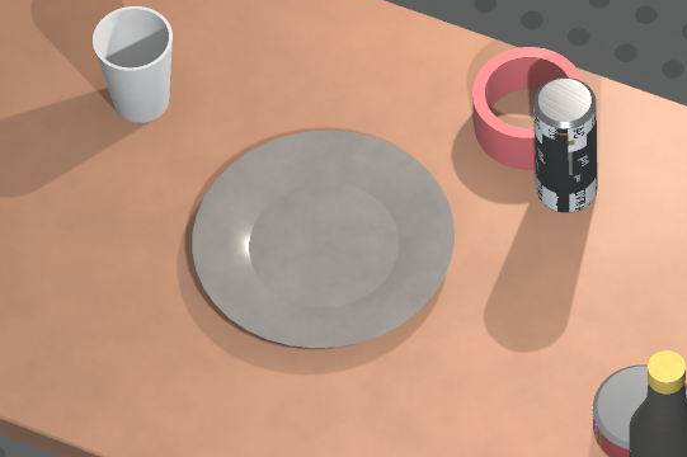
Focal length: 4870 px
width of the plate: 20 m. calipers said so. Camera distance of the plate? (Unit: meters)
4.18 m, roughly.
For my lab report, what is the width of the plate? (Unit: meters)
That 20 m doesn't fit this picture. I'd estimate 0.22 m.
